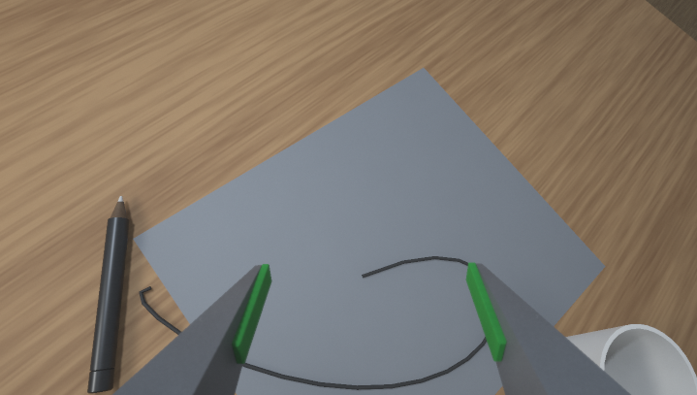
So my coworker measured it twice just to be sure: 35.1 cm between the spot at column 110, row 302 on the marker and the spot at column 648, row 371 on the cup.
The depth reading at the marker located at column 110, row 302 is 25.5 cm.
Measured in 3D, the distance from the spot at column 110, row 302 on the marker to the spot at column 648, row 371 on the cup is 35.1 cm.
